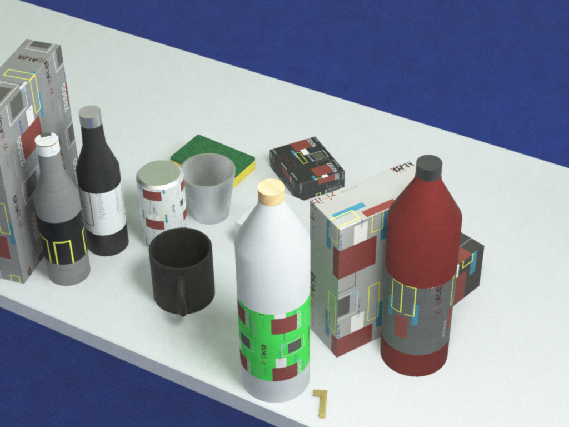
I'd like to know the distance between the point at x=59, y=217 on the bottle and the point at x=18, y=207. 6cm
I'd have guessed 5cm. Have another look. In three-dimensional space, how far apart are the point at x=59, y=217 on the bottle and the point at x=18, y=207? 6cm
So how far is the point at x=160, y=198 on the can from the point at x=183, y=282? 14cm
